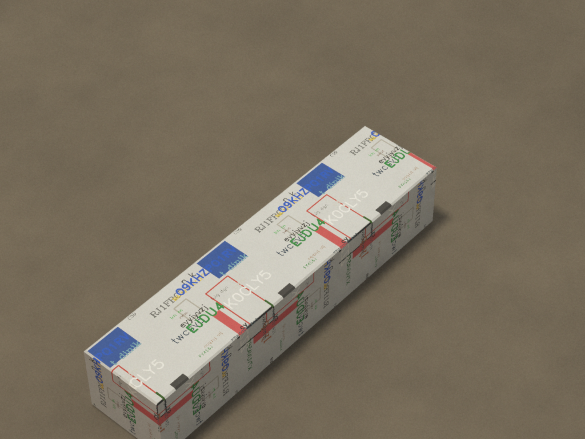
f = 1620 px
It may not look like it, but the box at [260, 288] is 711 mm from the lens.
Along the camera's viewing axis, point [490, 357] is 732 mm out.
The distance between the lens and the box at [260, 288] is 711 mm.
